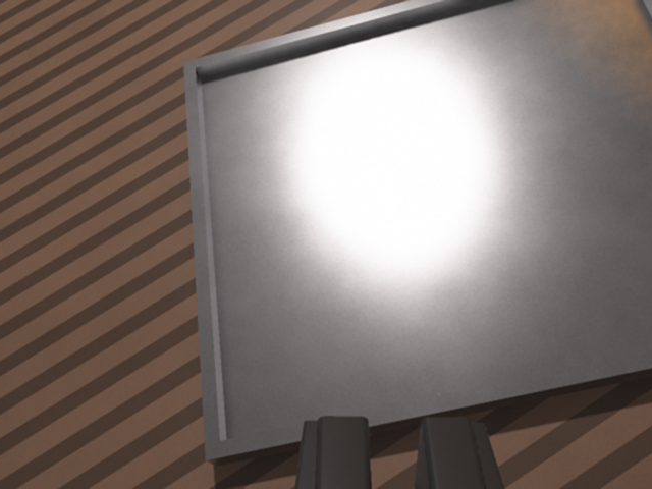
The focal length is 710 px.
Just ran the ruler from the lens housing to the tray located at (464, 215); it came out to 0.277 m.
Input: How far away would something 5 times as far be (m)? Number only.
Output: 1.385
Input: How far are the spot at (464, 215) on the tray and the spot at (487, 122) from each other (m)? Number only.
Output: 0.045
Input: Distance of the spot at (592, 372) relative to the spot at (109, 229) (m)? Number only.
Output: 0.208
